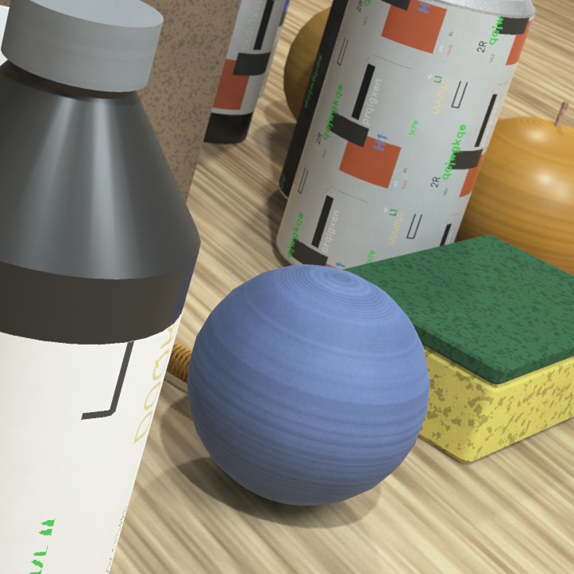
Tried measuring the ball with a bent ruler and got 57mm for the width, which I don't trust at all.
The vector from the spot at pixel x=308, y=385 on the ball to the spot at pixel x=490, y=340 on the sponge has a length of 112mm.
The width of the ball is 65mm.
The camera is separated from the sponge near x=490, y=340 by 475mm.
